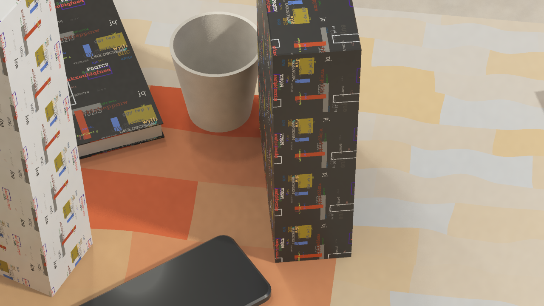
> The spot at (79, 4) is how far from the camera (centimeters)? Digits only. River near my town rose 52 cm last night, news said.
129.8
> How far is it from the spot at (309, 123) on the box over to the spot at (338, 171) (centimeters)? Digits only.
5.6
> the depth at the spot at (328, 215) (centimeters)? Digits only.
108.9
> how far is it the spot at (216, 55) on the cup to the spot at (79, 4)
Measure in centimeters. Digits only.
15.1
